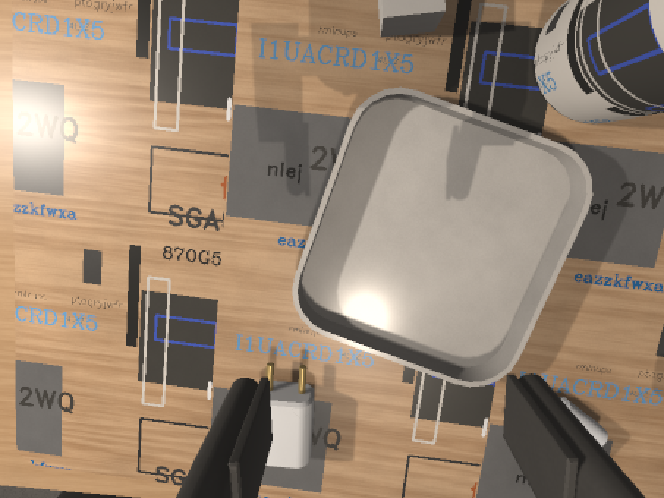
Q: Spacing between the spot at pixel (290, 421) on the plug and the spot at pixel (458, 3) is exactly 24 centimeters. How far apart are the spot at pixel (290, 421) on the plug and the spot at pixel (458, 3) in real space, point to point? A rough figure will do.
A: 24 centimeters
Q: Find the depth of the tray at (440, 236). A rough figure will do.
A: 22 centimeters
